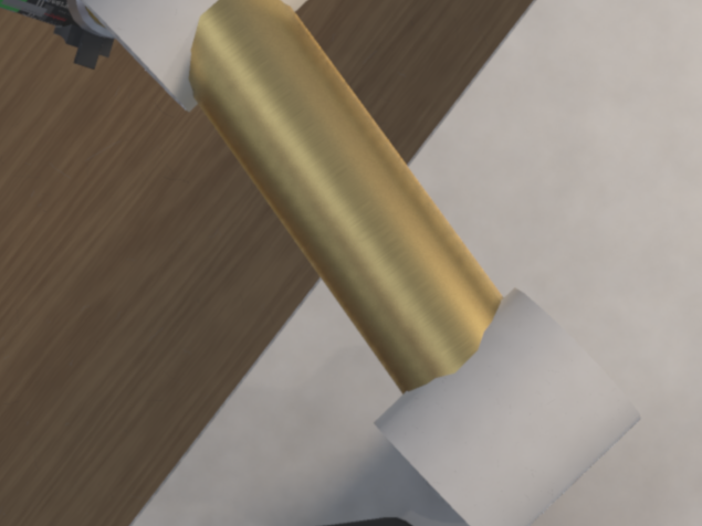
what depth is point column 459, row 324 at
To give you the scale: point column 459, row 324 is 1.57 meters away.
1.57 meters

